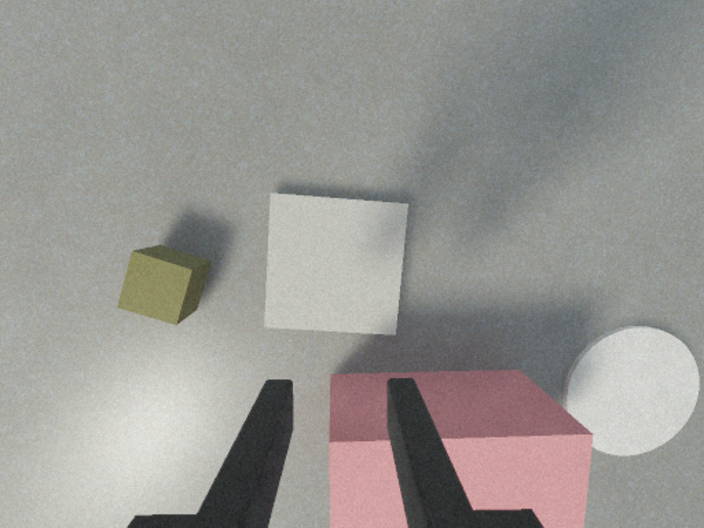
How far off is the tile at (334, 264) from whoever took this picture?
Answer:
21.5 cm.
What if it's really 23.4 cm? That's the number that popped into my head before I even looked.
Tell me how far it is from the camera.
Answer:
21.5 cm.
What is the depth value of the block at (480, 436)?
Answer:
17 cm.
